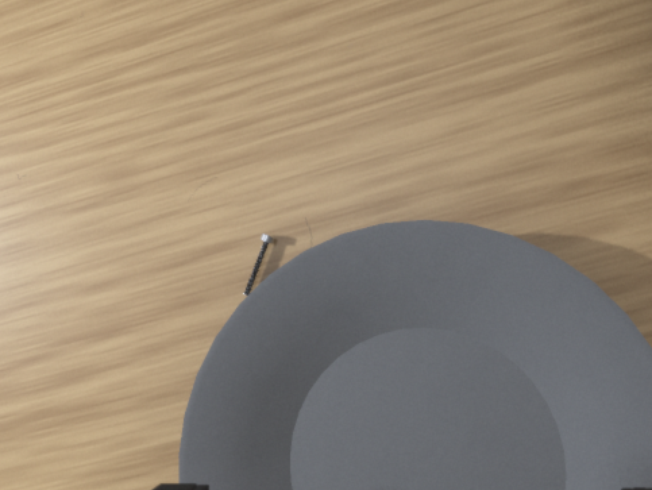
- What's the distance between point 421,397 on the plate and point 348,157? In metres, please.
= 0.104
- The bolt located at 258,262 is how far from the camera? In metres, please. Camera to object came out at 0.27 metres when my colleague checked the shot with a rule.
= 0.27
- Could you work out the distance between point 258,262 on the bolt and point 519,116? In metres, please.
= 0.119
